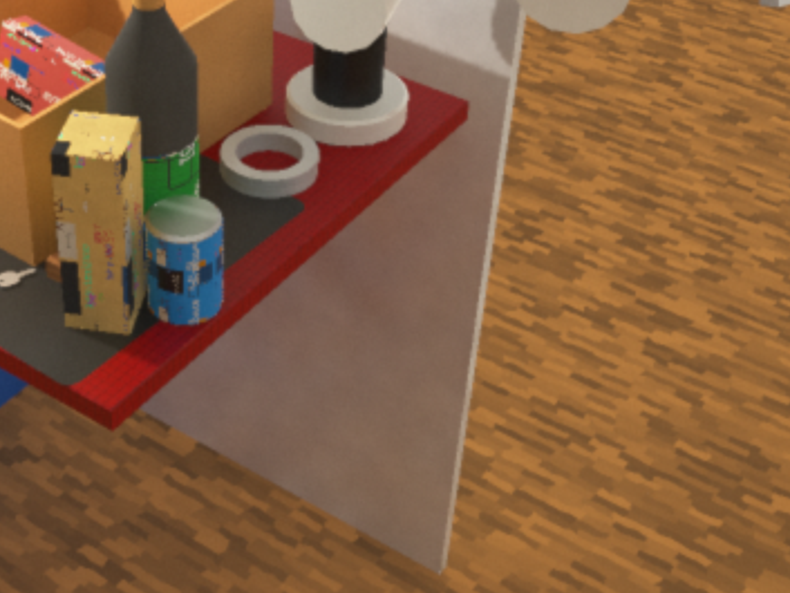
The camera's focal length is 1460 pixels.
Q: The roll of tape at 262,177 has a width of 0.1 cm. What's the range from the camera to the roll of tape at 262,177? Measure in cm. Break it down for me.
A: 0.1 cm can't be right, so I'll go by the picture.
Actual size: about 10.3 cm
Edges: (222, 162), (316, 162)
Size in pixels = 316 - 222 = 94 px
Depth = focal length * actual size / size in pixels = 1460 * 10.3 / 94 = 160.0 cm
